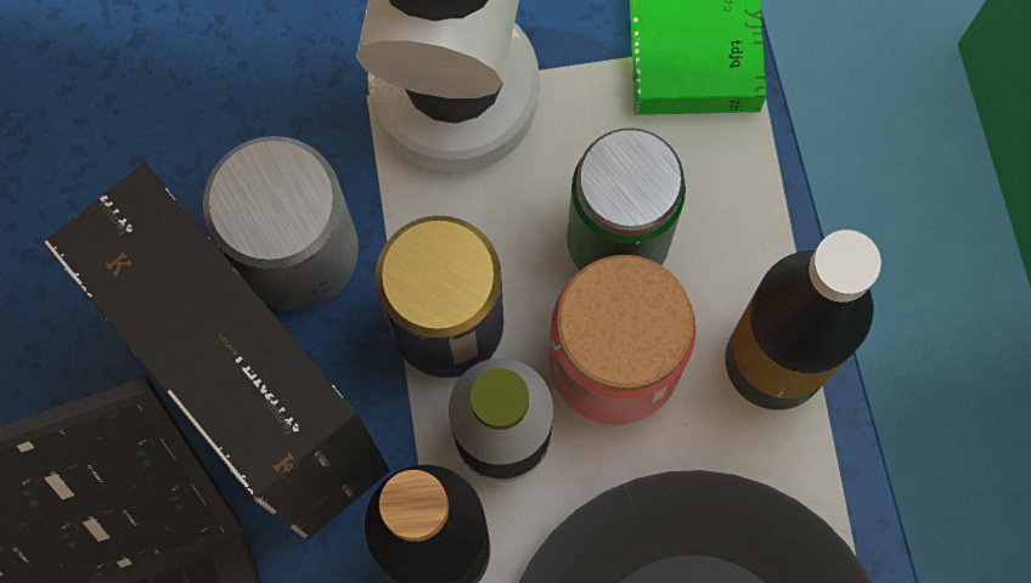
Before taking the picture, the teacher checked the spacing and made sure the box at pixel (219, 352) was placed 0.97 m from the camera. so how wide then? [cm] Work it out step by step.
Distance ≈ 97.0 cm (as stated)
Opposite edges: (169, 396), (271, 312)
Apparent size = sqrt((271 - 169)^2 + (396 - 312)^2) = 132 px
Focal length ≈ 1730 px
Physical size = distance * apparent size / focal length = 97.0 * 132 / 1730 = 7.4 cm
